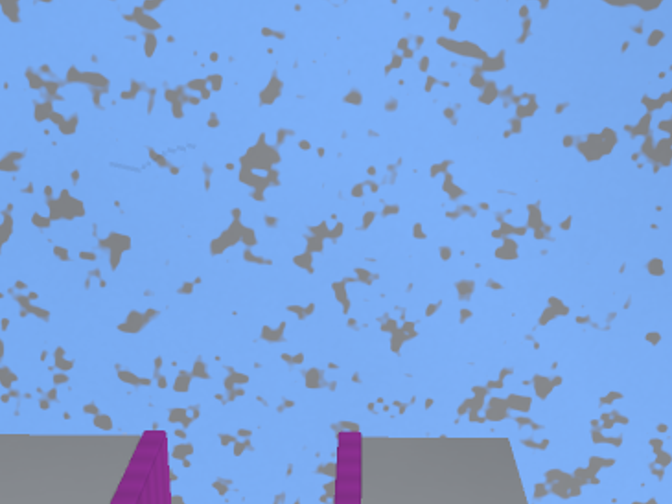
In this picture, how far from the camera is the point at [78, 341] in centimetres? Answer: 11.2 centimetres.
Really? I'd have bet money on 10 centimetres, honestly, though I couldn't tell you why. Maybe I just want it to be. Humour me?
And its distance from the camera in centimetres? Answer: 11.2 centimetres.
